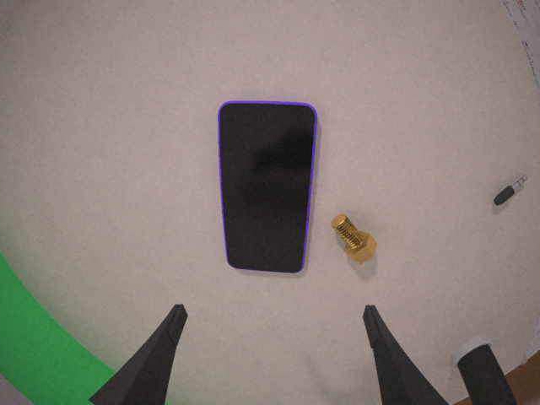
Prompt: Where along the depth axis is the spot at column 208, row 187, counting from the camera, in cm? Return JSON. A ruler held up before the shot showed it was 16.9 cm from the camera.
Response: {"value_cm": 16.9}

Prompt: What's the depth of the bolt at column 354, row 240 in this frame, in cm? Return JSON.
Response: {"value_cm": 15.7}

